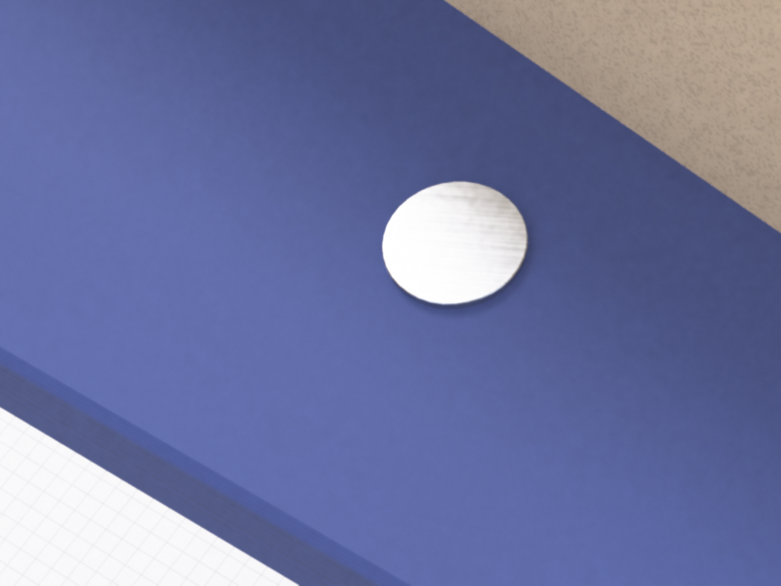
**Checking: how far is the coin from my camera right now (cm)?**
36.1 centimetres

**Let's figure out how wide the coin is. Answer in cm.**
2.6 centimetres

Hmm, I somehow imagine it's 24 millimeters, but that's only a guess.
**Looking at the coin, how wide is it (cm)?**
2.6 centimetres

